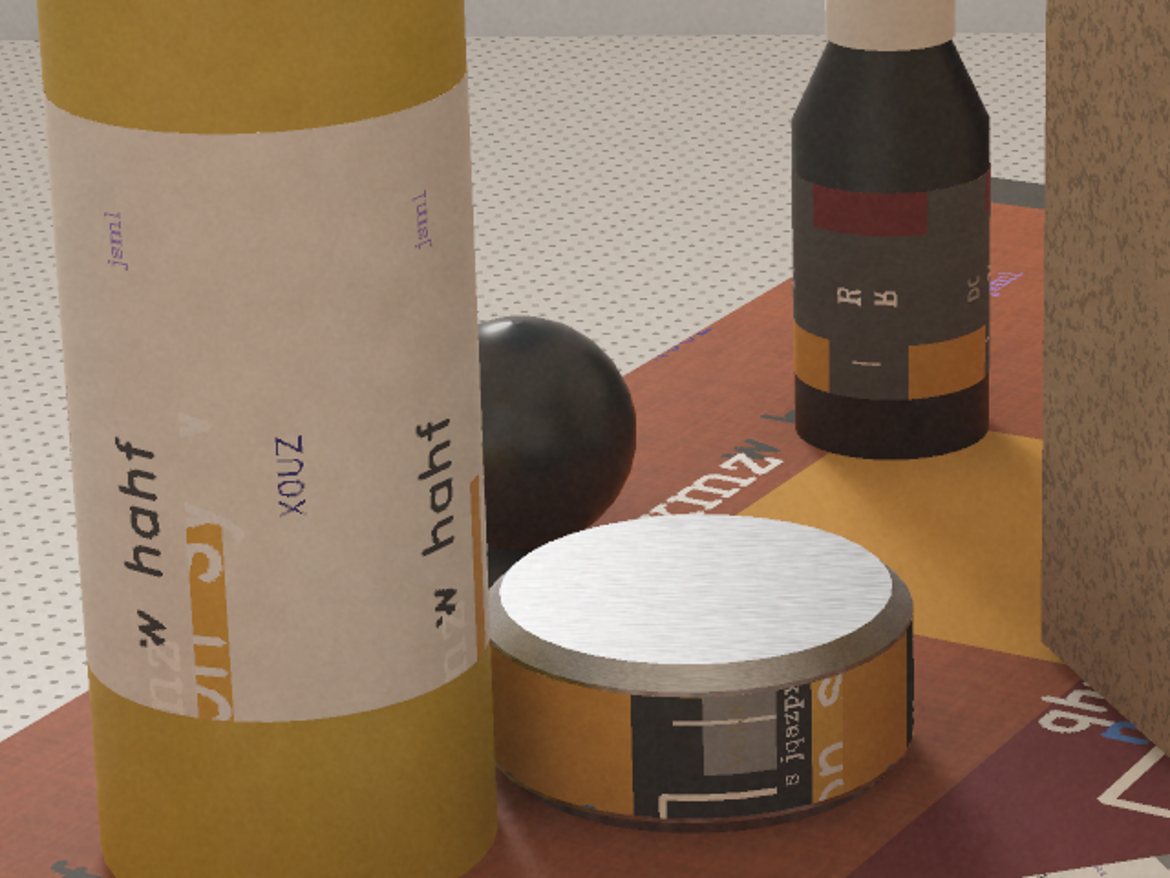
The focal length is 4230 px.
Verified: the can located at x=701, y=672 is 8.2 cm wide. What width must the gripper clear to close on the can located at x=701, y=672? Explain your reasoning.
Physical size = 8.2 cm (given)
Answer: 8.2 cm
